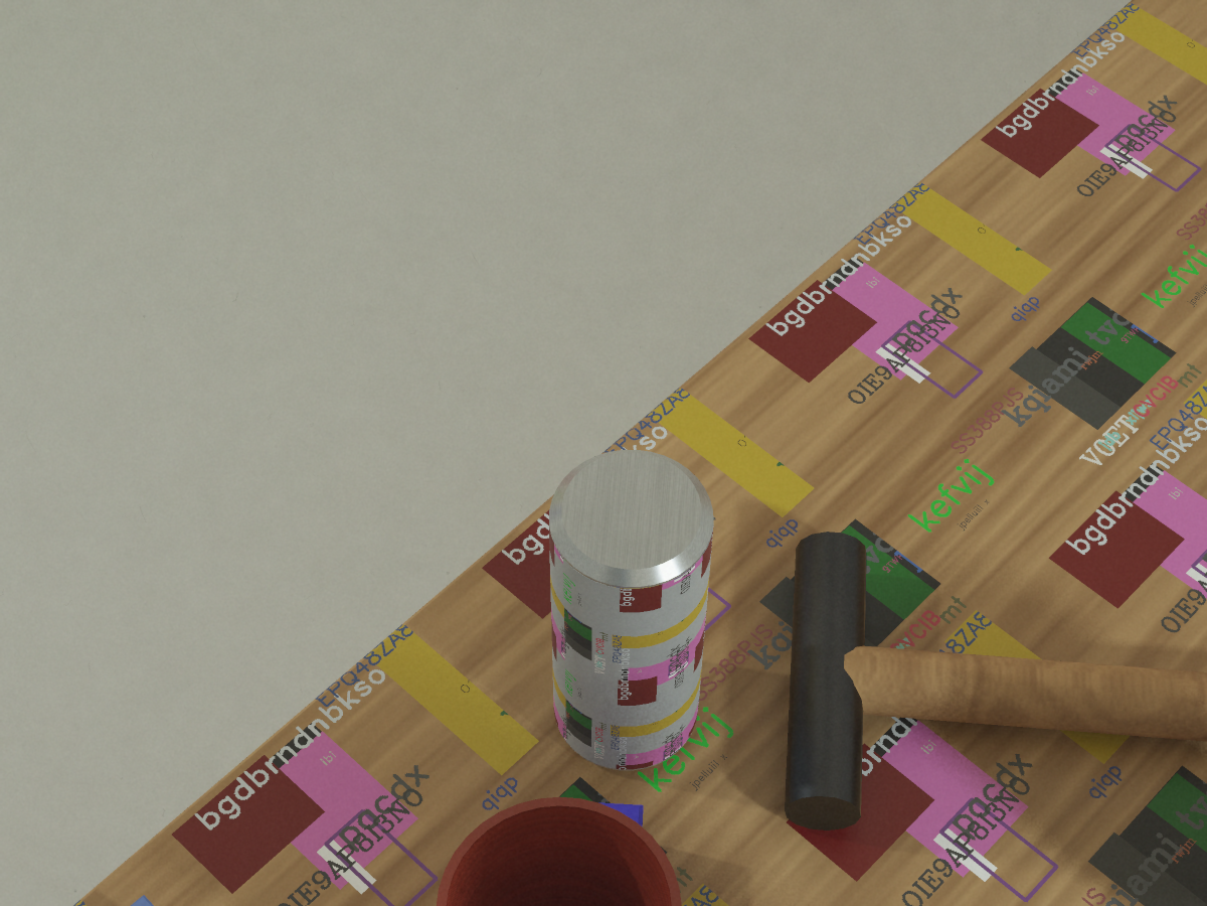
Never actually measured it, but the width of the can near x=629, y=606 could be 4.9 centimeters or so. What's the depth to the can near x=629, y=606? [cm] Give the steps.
Real size ≈ 5.1 cm
Edge pixels: (551, 610), (705, 610)
Apparent size = 705 - 551 = 154 px
Focal length ≈ 2240 px
Depth = focal length × real size / apparent size = 2240 × 5.1 / 154 = 74.2 cm
